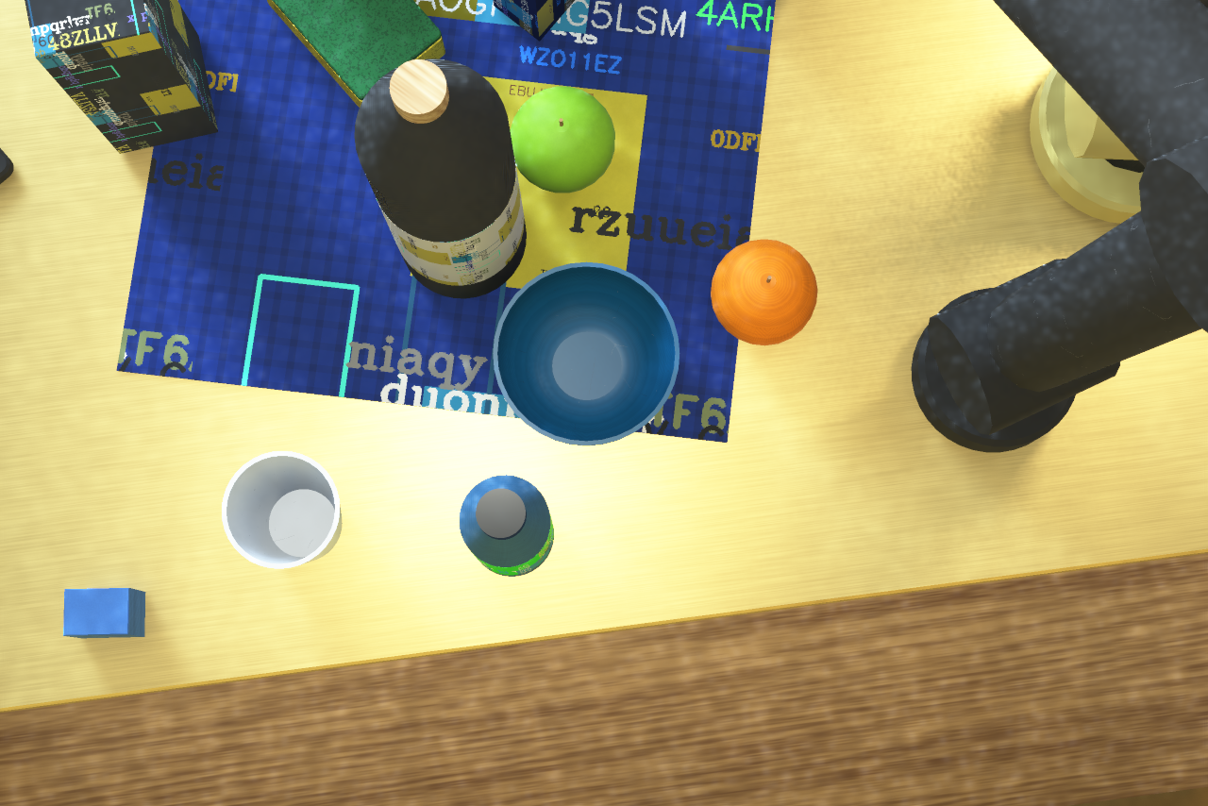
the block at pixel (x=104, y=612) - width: 3.2 centimeters.
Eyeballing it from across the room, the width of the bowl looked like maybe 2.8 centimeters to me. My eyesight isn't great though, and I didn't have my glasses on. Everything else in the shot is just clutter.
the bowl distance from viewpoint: 125.2 centimeters.
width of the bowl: 12.2 centimeters.
